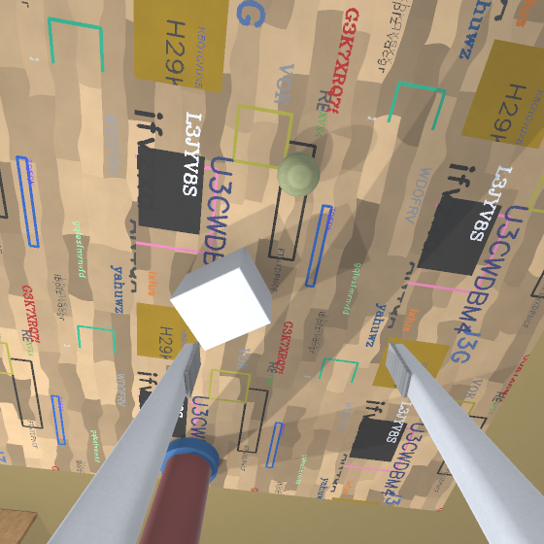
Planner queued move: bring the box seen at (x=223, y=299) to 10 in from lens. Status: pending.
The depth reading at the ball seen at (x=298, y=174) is 11.5 in.
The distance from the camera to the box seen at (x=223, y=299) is 12.5 in.
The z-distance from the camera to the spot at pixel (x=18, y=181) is 13.3 in.
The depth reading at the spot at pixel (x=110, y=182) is 13.3 in.
